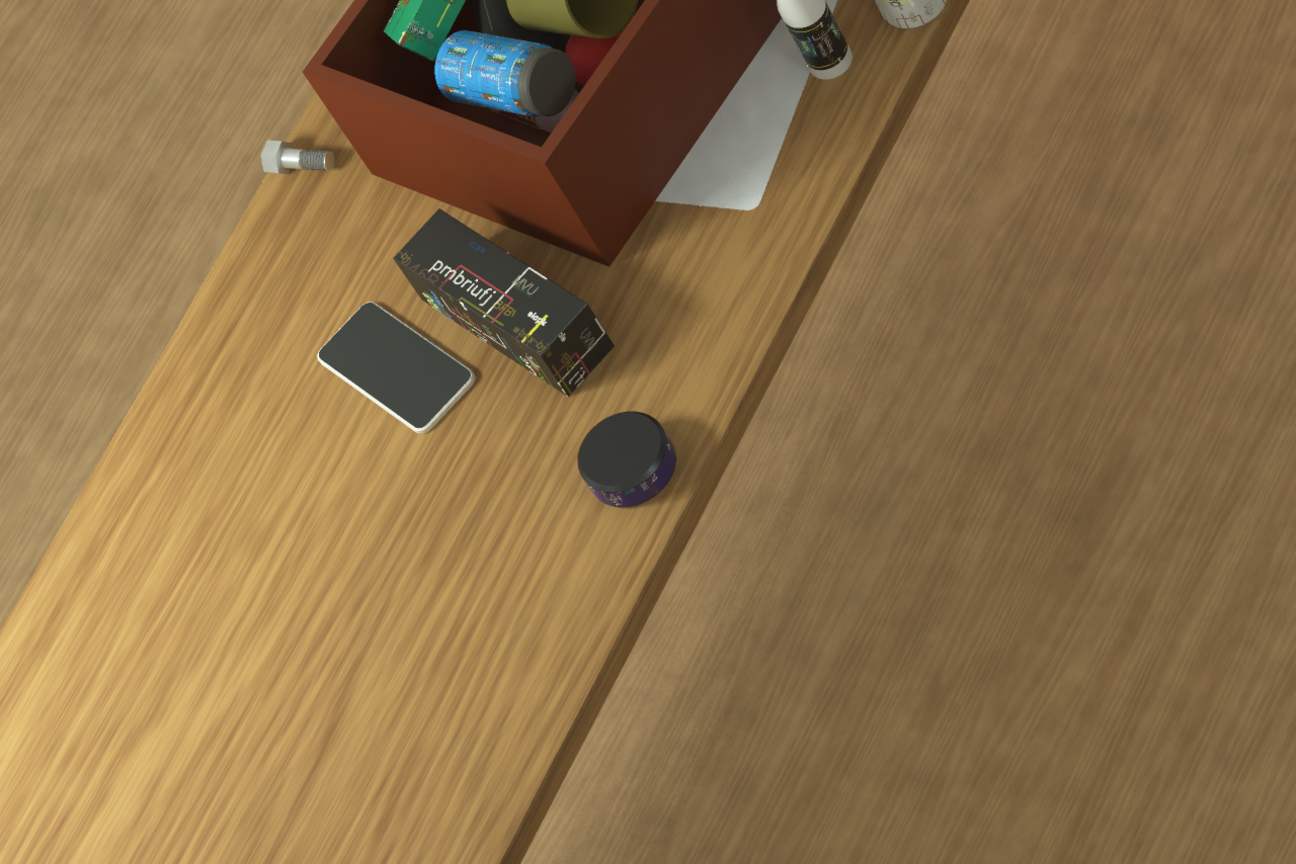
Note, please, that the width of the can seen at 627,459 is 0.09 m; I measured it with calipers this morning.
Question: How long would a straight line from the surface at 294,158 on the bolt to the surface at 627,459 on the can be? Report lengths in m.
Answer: 0.6

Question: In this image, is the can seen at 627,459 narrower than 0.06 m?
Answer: no

